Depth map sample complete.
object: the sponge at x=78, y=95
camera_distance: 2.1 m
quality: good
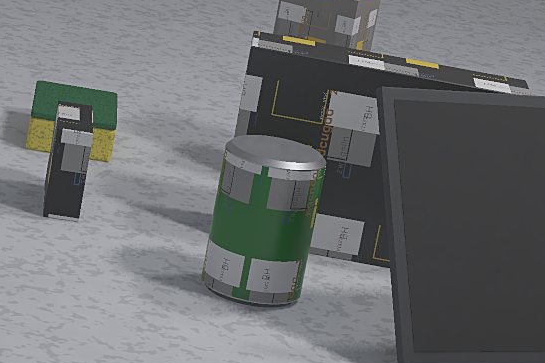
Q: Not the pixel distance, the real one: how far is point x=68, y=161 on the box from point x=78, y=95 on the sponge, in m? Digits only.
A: 0.28
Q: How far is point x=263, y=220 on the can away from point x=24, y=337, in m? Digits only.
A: 0.23
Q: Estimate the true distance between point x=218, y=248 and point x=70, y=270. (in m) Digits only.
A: 0.12
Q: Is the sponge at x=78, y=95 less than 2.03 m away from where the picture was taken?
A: no
